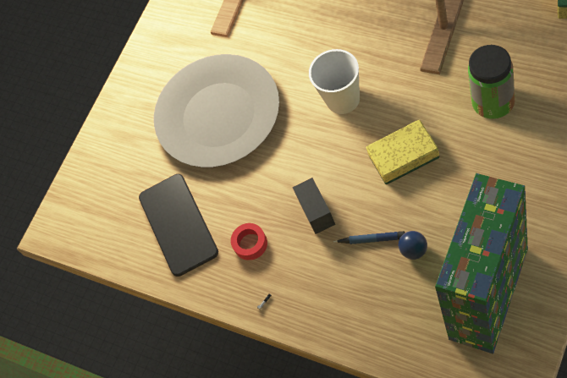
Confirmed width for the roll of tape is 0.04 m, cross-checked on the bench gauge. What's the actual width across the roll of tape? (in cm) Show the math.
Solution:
Actual span ~ 4.0 cm (your figure)
There's nothing to calculate: the width is 4.0 cm.
